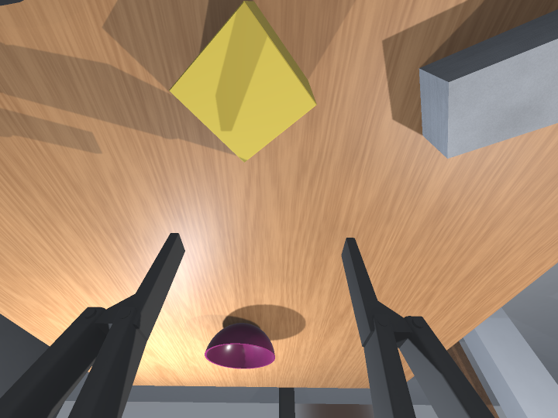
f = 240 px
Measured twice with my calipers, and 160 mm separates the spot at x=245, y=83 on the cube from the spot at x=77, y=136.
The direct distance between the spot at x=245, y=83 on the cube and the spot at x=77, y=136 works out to 160 mm.
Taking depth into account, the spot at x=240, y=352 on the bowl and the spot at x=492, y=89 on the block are 474 mm apart.
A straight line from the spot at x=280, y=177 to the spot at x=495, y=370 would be 1421 mm long.
